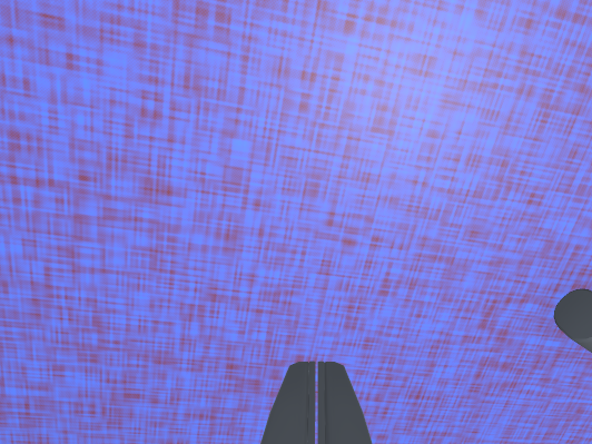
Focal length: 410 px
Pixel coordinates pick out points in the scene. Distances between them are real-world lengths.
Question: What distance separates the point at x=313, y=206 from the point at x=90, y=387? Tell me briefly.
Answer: Around 14.2 centimeters, point to point.

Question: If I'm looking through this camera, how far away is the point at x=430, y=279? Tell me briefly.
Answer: That's 19.2 centimeters.

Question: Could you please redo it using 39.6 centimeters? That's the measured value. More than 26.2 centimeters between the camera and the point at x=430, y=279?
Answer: Yep

